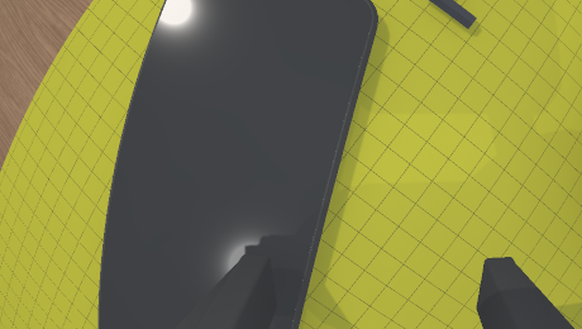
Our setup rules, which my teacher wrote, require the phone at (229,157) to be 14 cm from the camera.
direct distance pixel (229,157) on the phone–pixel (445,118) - 6.7 cm
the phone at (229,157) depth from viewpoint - 10.9 cm
